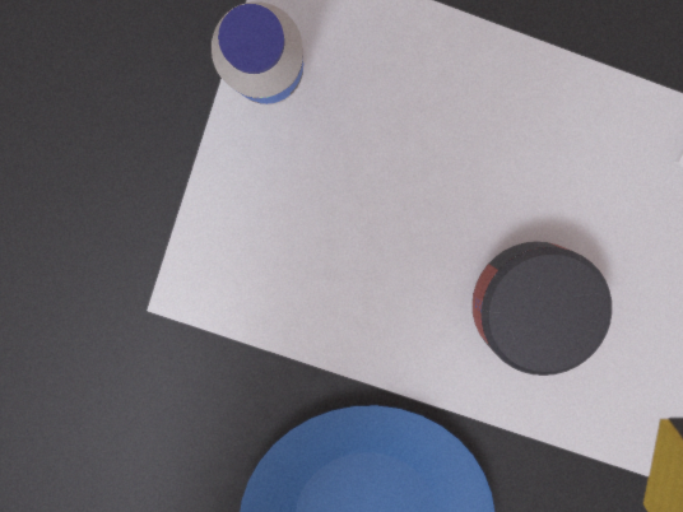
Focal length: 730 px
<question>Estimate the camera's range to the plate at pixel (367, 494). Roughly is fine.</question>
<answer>52 cm.</answer>
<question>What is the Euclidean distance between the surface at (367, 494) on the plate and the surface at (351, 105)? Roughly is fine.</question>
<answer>27 cm.</answer>
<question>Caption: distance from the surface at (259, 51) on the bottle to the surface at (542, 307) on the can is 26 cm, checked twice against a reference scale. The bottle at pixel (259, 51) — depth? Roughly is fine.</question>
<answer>35 cm.</answer>
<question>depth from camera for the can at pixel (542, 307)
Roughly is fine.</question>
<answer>49 cm.</answer>
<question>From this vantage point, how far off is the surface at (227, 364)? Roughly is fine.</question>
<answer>52 cm.</answer>
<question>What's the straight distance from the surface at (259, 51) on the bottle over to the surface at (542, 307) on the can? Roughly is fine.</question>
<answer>26 cm.</answer>
